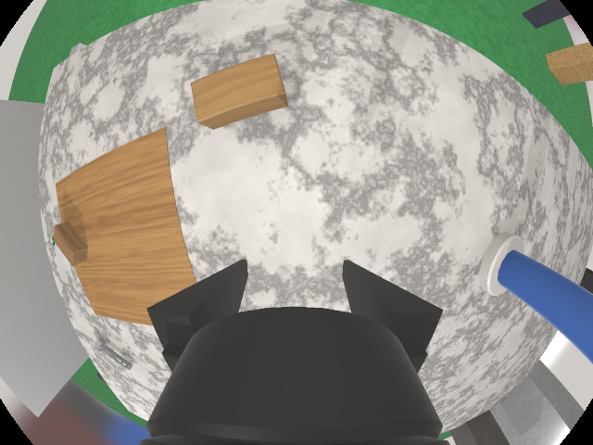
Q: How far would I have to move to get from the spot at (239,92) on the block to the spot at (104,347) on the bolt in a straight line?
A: 0.489 m
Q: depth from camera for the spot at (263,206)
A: 0.192 m
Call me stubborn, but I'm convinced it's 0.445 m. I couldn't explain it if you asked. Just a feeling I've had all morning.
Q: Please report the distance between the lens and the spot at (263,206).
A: 0.192 m
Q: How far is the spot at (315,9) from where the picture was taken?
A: 0.142 m
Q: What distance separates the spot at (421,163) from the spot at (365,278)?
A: 0.15 m
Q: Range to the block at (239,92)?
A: 0.135 m
